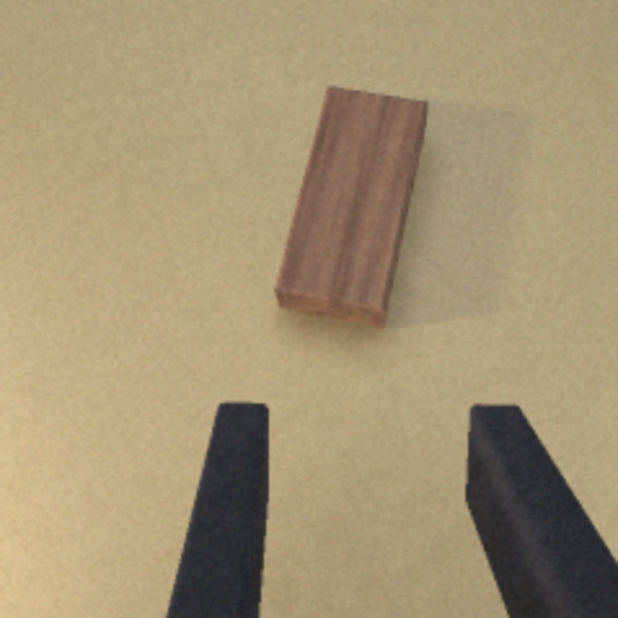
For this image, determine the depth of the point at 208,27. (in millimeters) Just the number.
284

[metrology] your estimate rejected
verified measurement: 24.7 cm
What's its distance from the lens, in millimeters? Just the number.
247

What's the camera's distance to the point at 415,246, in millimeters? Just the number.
221

